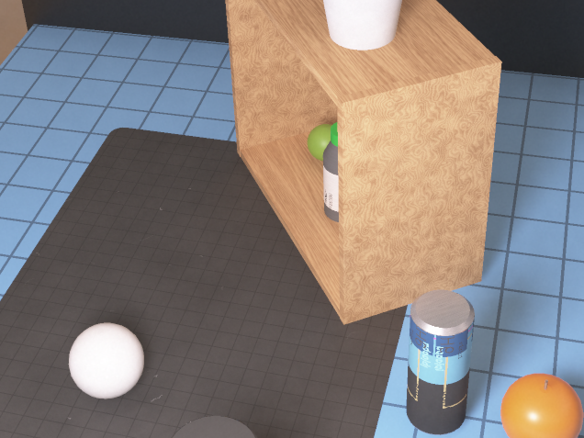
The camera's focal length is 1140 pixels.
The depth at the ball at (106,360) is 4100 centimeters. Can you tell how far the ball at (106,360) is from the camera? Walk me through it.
4100 centimeters can't be right, so I'll go by the picture.
Actual size ~ 6.7 cm
Endpoints: (69, 360), (143, 360)
Size in the image = 143 - 69 = 74 px
Distance = focal length * actual size / size in the image = 1140 * 6.7 / 74 = 103.2 cm
